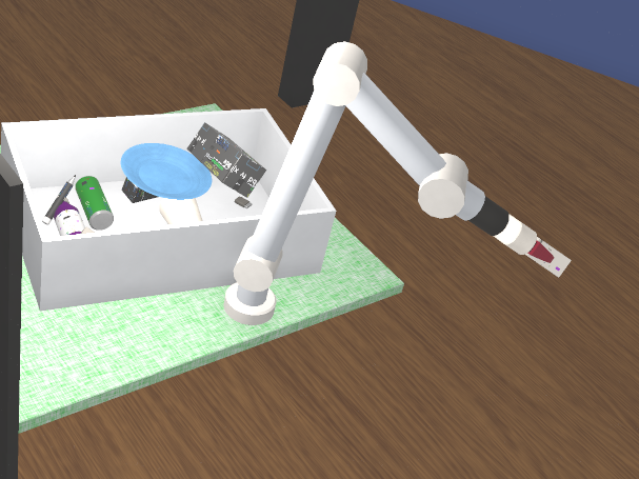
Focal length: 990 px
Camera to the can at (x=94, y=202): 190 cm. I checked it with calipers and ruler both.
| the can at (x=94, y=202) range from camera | 190 cm. |
